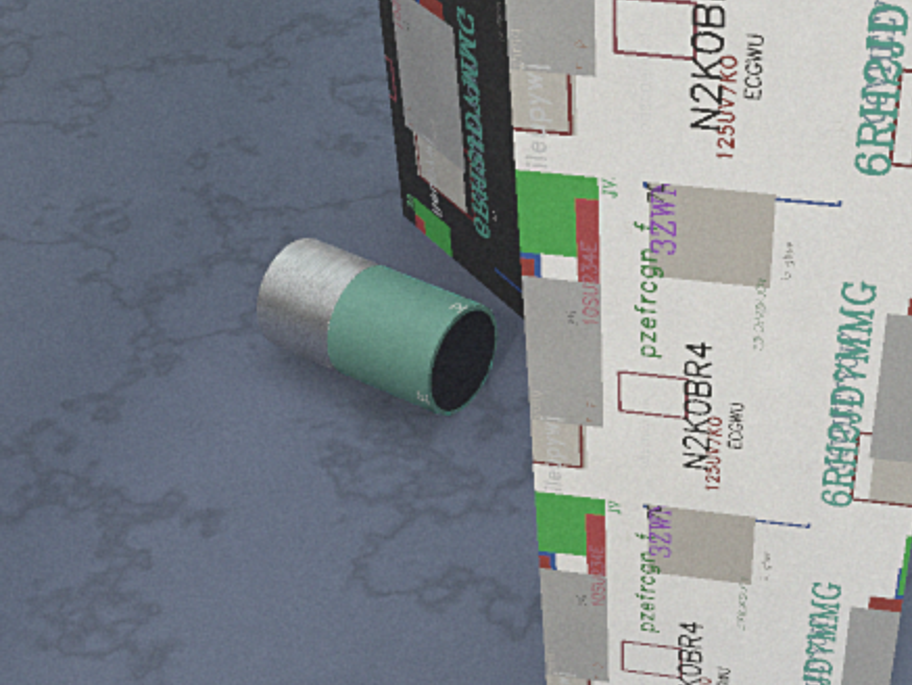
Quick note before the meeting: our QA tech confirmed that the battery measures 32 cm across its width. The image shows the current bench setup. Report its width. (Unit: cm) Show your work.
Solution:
32 cm can't be right, so I'll go by the picture.
Distance from the camera ≈ 45.9 cm
Endpoints: (355, 378), (397, 271)
Apparent size = √((397 − 355)² + (378 − 271)²) = 115 px
Focal length ≈ 1650 px
Real size = distance from the camera × apparent size ÷ focal length = 45.9 × 115 ÷ 1650 = 3.2 cm
